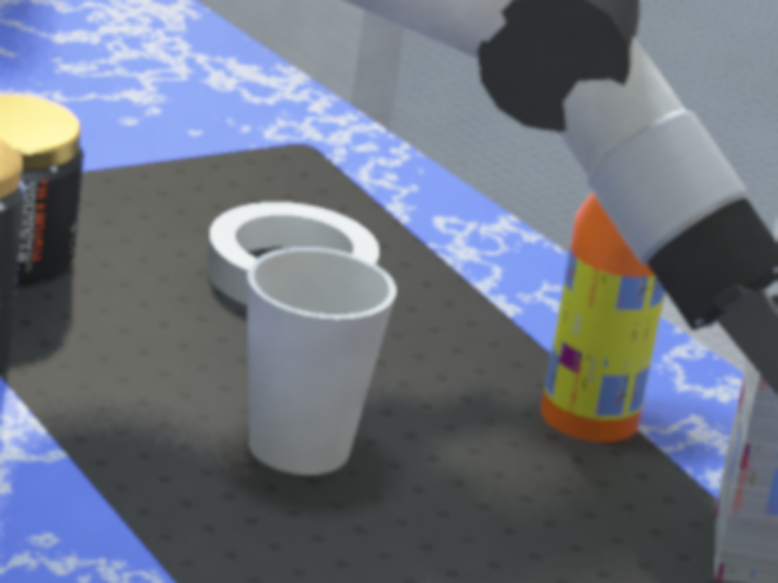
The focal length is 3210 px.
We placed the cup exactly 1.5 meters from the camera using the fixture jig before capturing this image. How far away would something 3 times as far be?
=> 4.5 meters.
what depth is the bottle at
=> About 1.57 meters.
